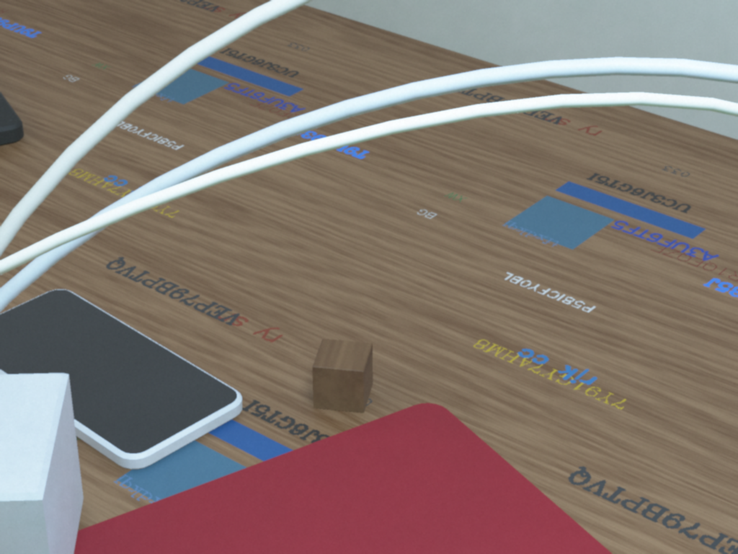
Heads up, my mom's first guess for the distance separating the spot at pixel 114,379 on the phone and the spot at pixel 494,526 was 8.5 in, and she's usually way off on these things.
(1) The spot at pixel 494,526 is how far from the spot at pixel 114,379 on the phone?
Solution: 7.7 in
